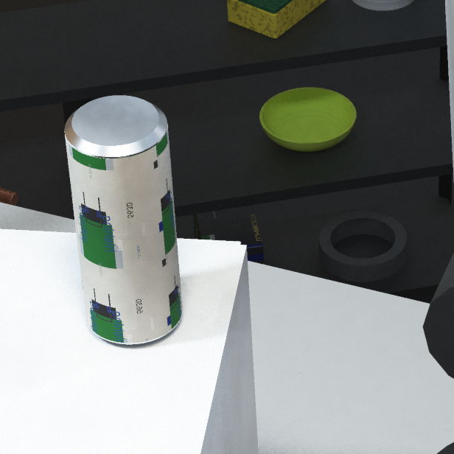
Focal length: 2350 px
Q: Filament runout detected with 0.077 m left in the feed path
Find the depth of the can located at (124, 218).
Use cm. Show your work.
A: Real span: about 13.9 cm
Edges: (113, 96), (134, 344)
Span in pixels = sqrt((134 - 113)^2 + (344 - 96)^2) = 249 px
Depth = focal length * real span / span in pixels = 2350 * 13.9 / 249 = 131.2 cm
